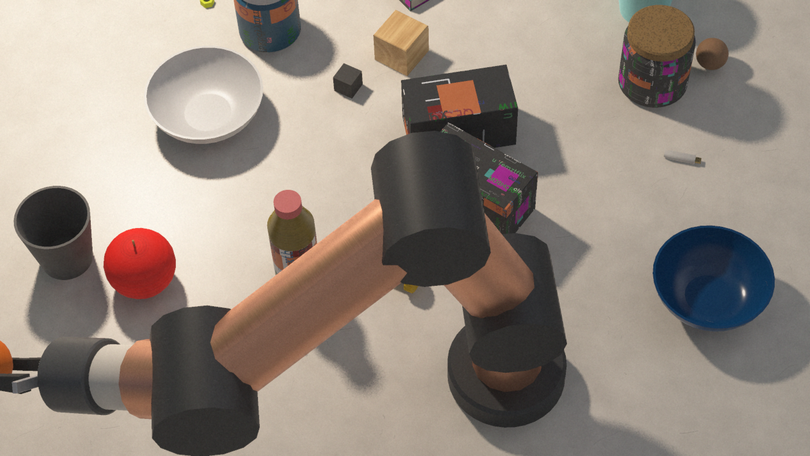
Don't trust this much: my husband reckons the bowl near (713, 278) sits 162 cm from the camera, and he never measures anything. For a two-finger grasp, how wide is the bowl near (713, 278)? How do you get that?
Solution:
Depth ≈ 178.2 cm
Edge pixels: (653, 278), (774, 278)
Span in pixels = 774 − 653 = 121 px
Focal length ≈ 1600 px
True span = depth × span in pixels ÷ focal length = 178.2 × 121 ÷ 1600 = 13.5 cm
